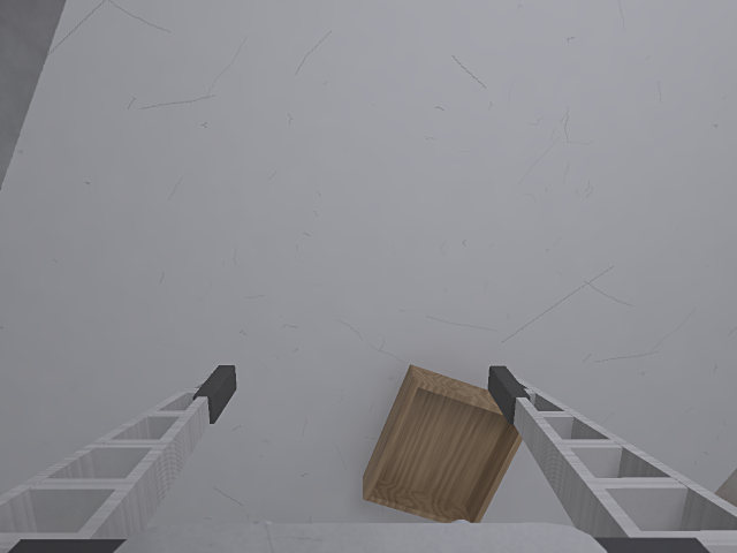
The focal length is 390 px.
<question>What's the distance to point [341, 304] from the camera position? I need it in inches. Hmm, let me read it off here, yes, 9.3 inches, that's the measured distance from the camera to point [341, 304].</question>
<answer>The distance from the camera to point [341, 304] is 9.3 inches.</answer>
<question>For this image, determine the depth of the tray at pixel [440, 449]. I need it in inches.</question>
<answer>The camera sees the tray at pixel [440, 449] at a depth of 10.1 inches.</answer>
